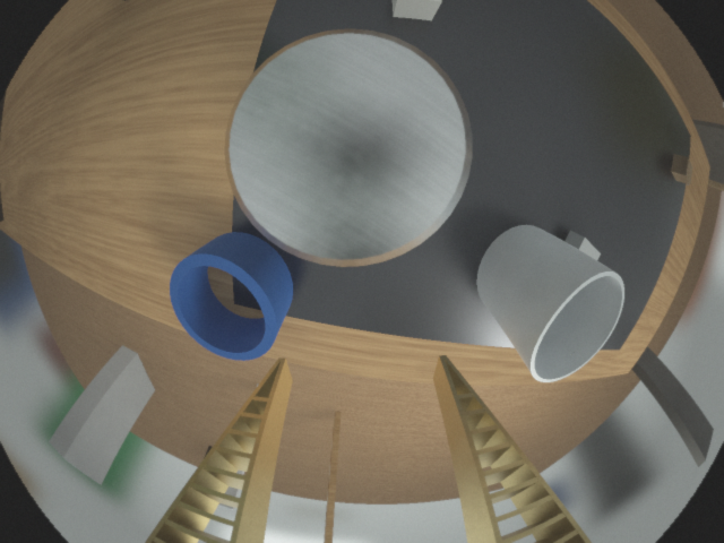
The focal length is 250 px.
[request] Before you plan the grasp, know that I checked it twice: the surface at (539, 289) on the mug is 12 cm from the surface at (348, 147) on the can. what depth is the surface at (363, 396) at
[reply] Roughly 125 cm
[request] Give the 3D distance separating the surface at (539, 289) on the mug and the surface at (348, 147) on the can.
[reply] 12 cm
